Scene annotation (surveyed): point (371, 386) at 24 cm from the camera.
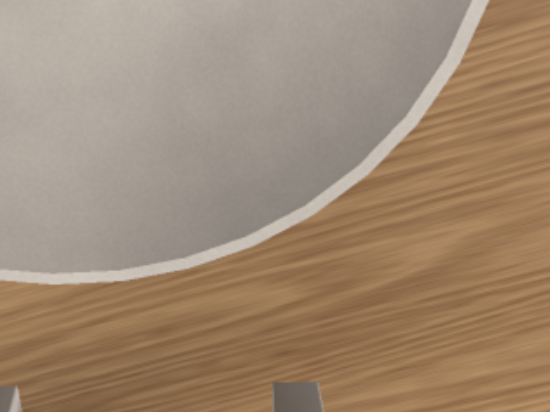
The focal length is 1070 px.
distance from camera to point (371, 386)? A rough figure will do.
24 cm

